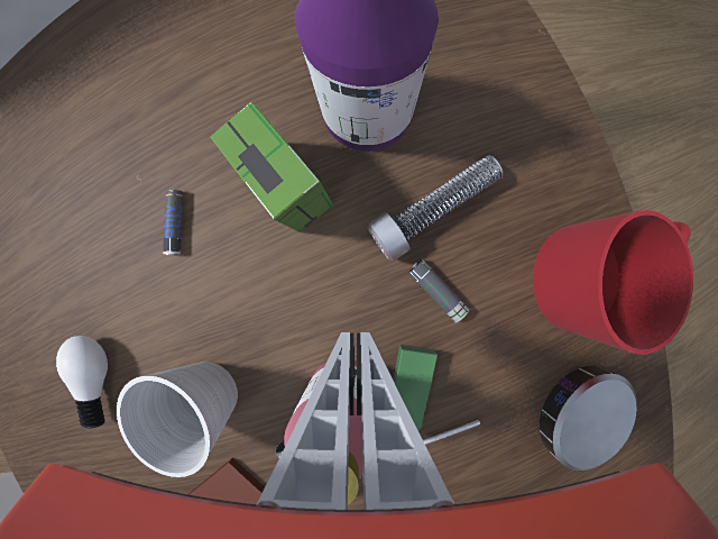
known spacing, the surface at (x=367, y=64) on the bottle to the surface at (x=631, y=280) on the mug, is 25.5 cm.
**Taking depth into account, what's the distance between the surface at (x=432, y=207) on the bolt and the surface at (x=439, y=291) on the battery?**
approximately 5.8 cm

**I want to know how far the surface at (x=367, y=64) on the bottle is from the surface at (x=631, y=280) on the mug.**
25.5 cm

